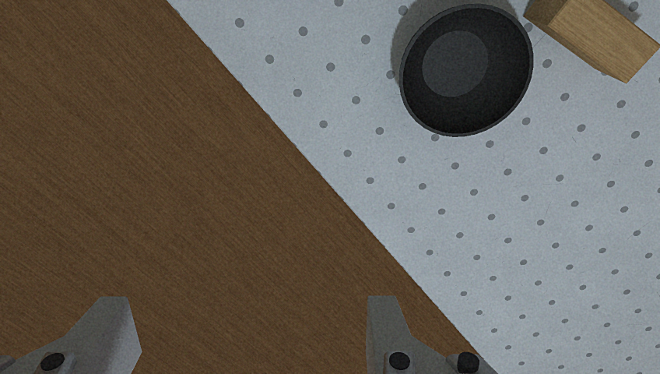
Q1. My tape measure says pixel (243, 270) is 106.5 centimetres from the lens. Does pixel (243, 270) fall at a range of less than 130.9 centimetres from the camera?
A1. yes

